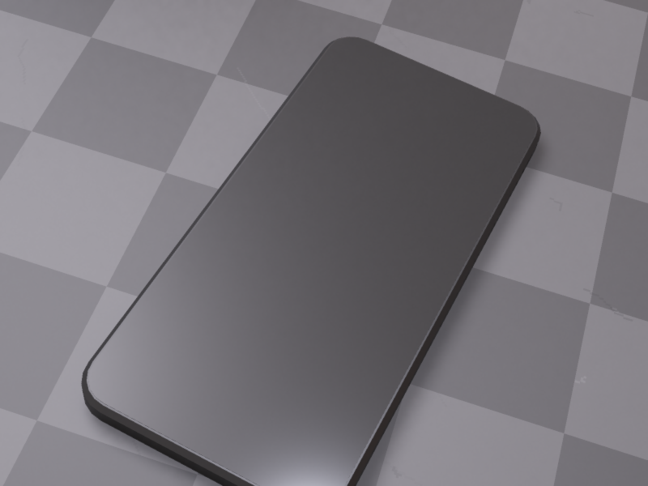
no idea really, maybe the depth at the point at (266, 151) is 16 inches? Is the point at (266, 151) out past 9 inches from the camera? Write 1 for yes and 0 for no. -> 1
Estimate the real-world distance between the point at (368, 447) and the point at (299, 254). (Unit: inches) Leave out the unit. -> 2.4
